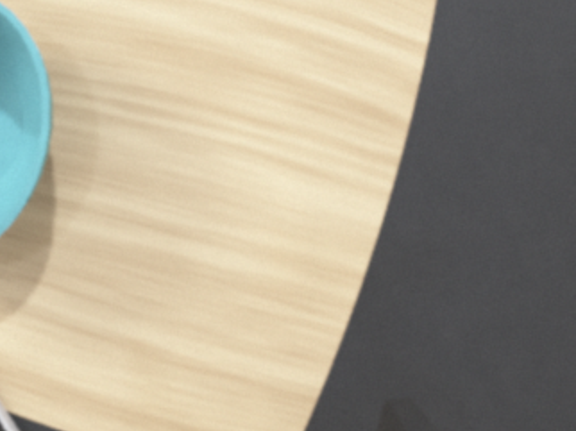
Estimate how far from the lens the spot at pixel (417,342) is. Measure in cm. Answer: 22.1
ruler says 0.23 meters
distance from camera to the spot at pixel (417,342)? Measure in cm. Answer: 23
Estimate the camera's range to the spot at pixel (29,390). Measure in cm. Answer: 20.6
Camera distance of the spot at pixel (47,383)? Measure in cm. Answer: 20.7
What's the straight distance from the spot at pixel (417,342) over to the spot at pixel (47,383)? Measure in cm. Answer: 19.4
